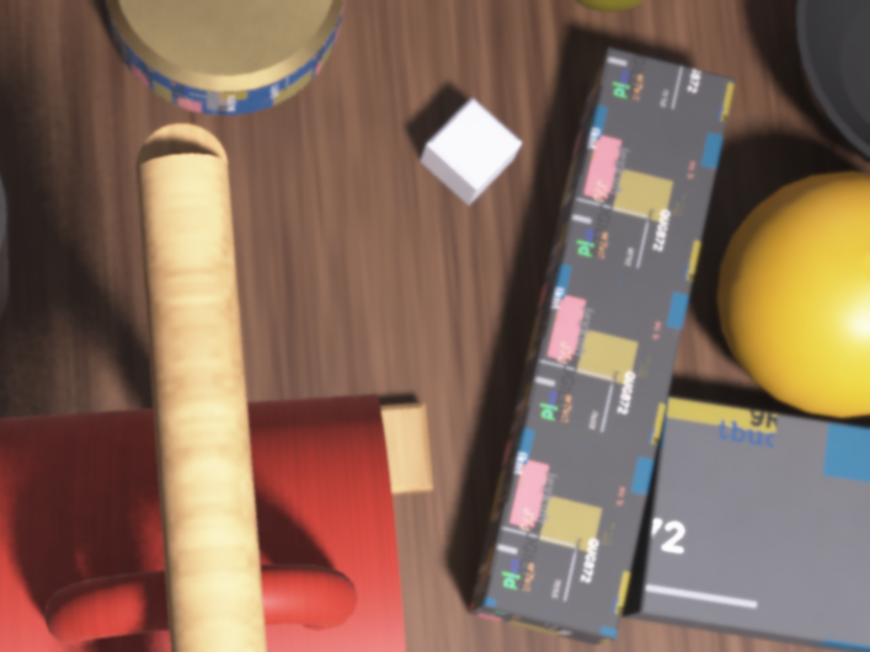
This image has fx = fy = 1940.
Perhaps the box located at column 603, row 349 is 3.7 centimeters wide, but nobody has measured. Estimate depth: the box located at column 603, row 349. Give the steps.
True size ~ 4.9 cm
Opposite edges: (532, 330), (674, 362)
Apparent size = sqrt((674 - 532)**2 + (362 - 330)**2) = 146 px
Distance from the camera = focal length * true size / apparent size = 1940 * 4.9 / 146 = 65.1 cm
